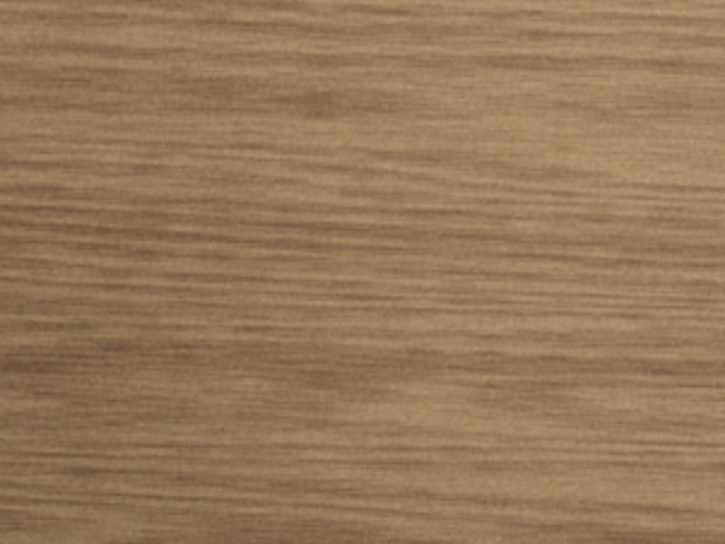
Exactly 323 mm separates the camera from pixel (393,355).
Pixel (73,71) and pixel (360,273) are 66 mm apart.
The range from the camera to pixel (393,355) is 323 mm.
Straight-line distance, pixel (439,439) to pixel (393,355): 19 mm.
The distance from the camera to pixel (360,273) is 321 mm.
